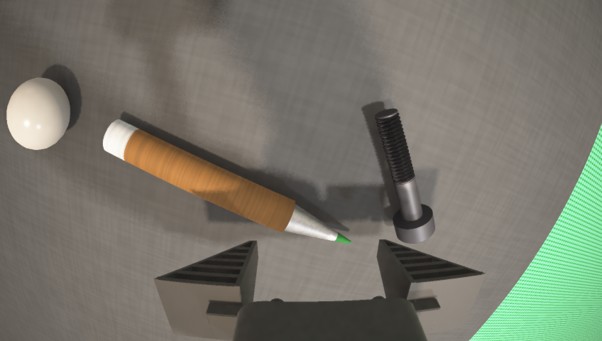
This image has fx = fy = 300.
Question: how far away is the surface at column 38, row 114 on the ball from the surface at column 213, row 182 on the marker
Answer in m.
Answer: 0.099

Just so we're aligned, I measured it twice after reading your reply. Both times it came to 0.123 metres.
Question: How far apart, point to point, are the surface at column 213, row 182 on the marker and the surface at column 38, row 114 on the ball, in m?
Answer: 0.123

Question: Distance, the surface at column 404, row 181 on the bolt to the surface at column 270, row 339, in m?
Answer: 0.123

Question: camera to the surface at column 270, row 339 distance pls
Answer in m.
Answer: 0.093

